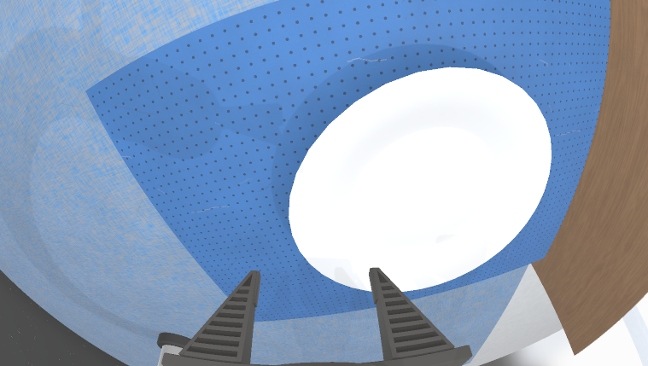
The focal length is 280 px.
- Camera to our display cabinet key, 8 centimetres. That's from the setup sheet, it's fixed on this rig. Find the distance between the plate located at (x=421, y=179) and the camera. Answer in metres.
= 0.206
